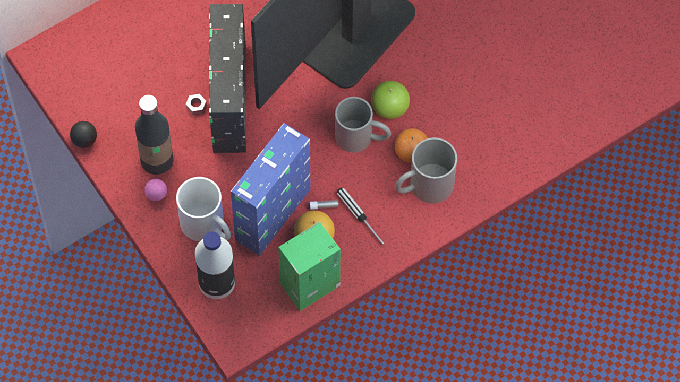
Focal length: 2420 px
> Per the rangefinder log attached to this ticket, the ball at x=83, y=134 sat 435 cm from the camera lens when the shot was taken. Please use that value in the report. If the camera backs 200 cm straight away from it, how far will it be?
That comes to 635 cm.
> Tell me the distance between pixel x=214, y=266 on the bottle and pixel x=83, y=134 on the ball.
40 cm
